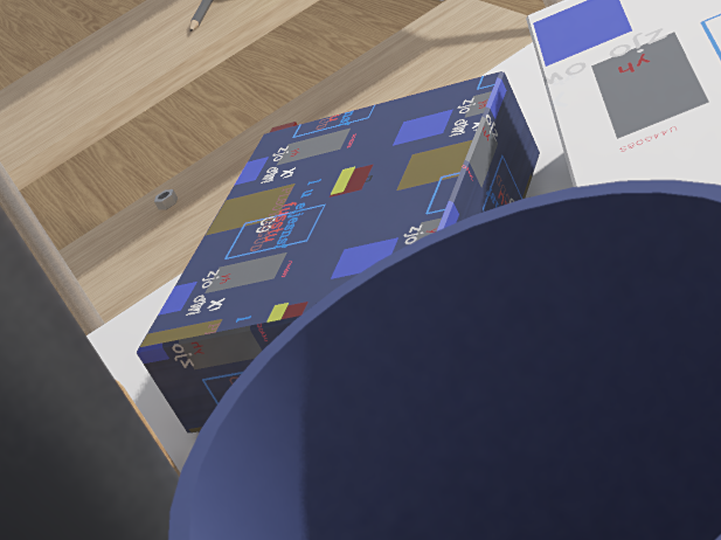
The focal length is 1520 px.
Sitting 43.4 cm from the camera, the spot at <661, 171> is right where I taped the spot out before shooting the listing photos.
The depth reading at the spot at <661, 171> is 43.4 cm.
